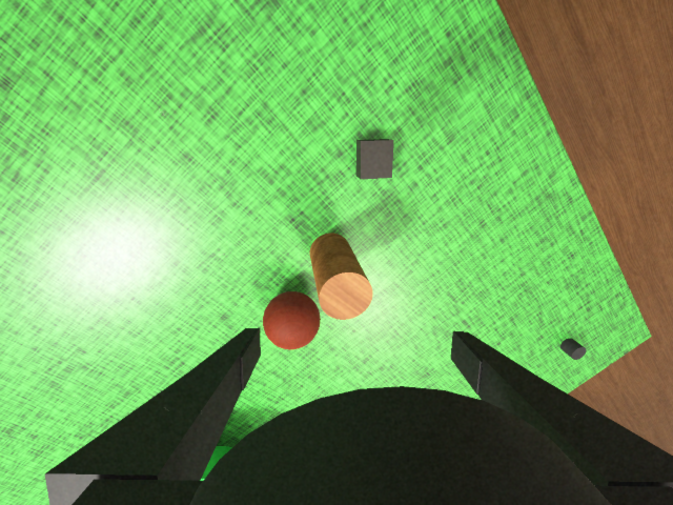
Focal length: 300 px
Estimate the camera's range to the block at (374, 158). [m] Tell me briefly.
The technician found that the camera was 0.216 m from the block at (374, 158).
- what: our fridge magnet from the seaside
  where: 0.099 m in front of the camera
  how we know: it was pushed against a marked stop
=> 0.216 m from the camera.
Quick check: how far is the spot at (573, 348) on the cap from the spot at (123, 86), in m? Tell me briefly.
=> It comes to 0.469 m.
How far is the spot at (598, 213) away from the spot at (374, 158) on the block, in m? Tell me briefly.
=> 1.353 m
